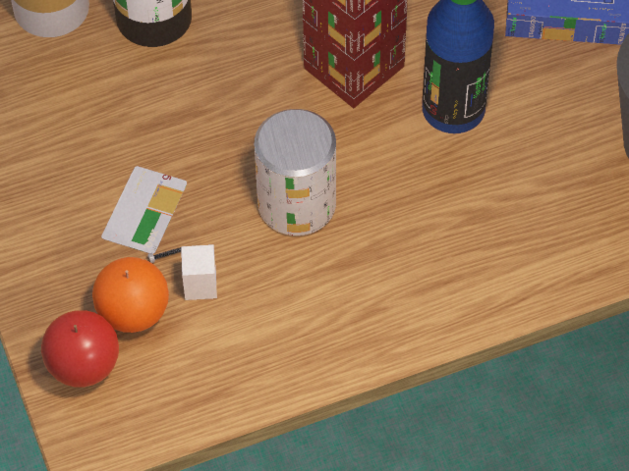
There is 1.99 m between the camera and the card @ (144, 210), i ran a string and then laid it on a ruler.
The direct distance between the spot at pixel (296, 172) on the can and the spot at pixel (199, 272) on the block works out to 0.13 m.
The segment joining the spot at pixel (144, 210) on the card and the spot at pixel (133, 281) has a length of 0.13 m.
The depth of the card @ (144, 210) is 1.99 m.
